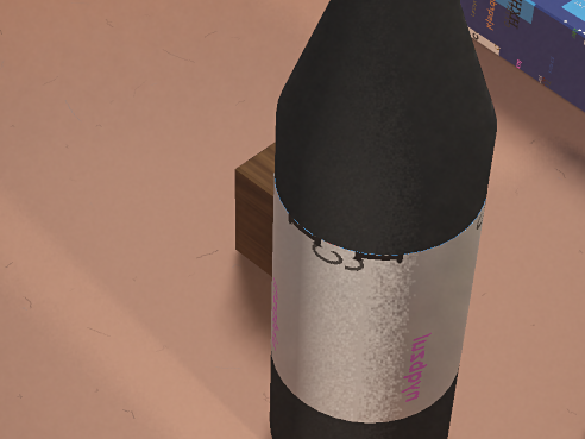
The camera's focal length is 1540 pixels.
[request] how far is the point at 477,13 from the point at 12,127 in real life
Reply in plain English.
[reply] roughly 198 millimetres
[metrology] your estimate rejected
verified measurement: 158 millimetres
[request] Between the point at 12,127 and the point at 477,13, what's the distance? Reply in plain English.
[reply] 158 millimetres, going by the figure you gave.
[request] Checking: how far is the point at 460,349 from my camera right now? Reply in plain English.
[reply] That's 376 millimetres.
